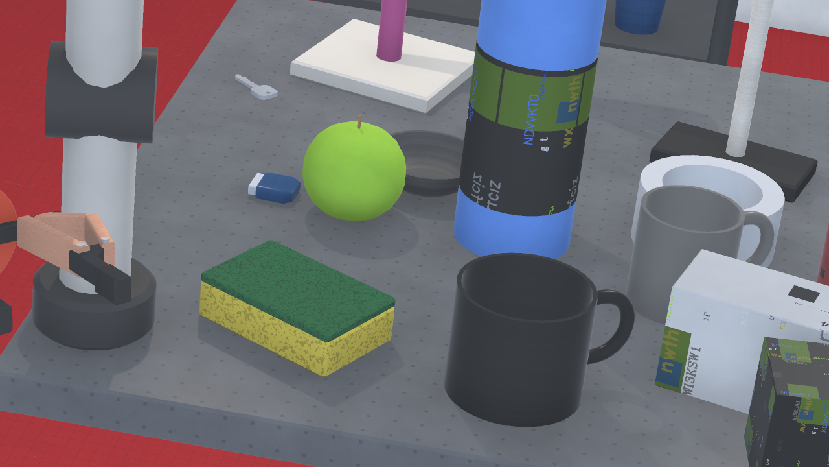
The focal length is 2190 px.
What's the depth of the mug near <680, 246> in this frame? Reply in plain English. The range from the camera to the mug near <680, 246> is 5 ft.
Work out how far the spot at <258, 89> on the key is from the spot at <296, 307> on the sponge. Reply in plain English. Between the spot at <258, 89> on the key and the spot at <296, 307> on the sponge, the distance is 1.4 ft.
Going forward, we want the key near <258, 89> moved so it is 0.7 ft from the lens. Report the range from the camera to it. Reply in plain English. The camera depth at the key near <258, 89> is 6 ft.
